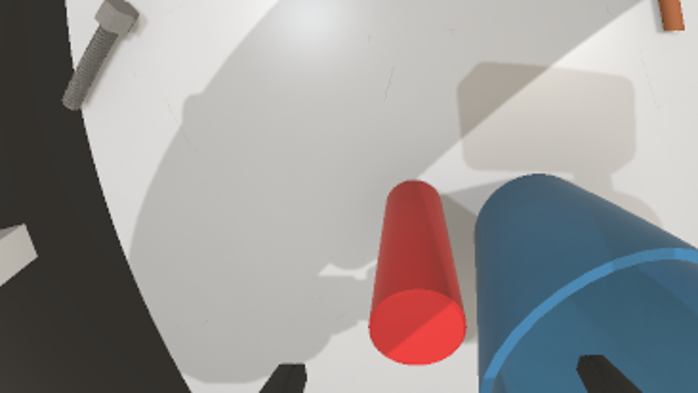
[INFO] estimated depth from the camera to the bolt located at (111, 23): 14.9 centimetres
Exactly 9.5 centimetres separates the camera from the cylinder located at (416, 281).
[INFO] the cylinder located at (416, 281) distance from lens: 9.5 centimetres
